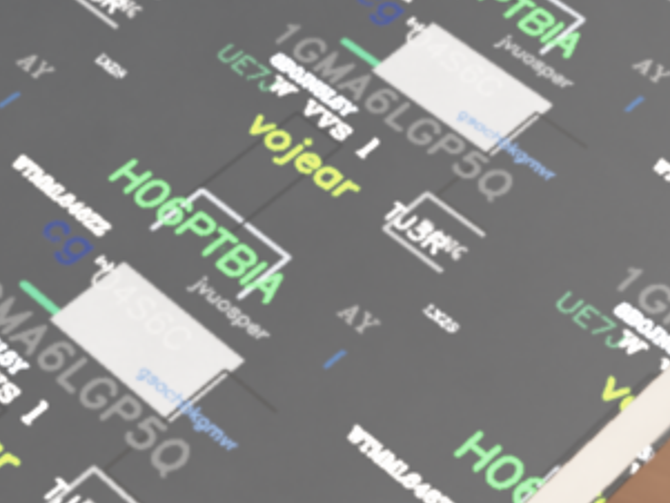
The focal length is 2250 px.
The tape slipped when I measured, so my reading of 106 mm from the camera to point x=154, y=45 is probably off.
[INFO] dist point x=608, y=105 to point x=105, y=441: 110 mm
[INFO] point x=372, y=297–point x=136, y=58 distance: 65 mm
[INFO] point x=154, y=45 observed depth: 397 mm
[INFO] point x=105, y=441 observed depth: 346 mm
